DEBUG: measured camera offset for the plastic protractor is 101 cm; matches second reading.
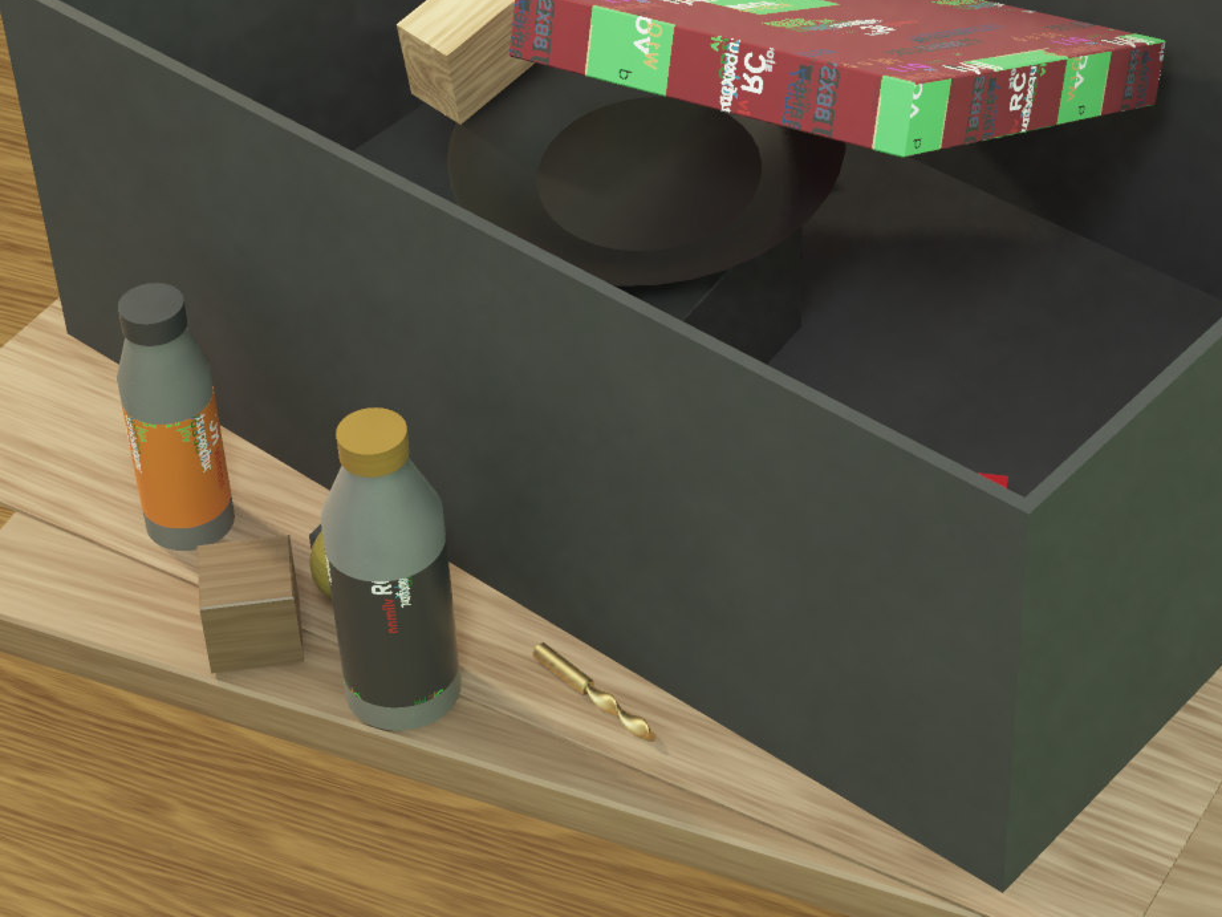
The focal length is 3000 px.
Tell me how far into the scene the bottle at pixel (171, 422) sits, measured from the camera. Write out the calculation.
Physical span ≈ 4.2 cm
Endpoints: (126, 425), (216, 408)
Apparent span = sqrt((216 - 126)^2 + (425 - 408)^2) = 92 px
Depth = focal length * physical span / apparent span = 3000 * 4.2 / 92 = 137.0 cm
